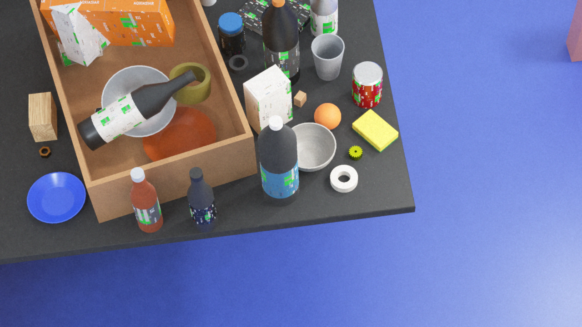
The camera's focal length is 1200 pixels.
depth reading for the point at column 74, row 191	2.92 metres
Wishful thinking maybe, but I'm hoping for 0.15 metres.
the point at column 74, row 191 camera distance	2.92 metres
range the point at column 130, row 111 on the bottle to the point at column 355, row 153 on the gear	0.55 metres
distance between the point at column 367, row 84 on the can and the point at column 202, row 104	0.43 metres
